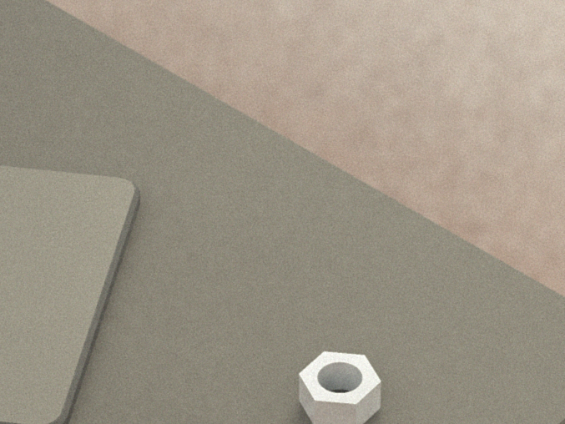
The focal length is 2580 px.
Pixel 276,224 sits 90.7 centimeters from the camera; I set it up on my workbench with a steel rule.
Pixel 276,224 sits 90.7 centimeters from the camera.
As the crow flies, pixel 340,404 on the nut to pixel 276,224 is 10.5 centimeters.
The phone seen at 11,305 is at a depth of 86.4 centimeters.
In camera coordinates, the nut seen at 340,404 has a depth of 82.1 centimeters.
